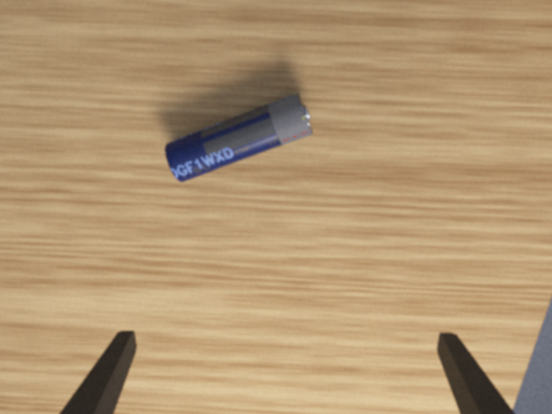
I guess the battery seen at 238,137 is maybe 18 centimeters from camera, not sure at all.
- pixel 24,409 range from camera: 34 centimeters.
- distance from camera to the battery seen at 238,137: 23 centimeters.
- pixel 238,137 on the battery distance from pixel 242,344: 14 centimeters.
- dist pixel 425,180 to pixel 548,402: 130 centimeters.
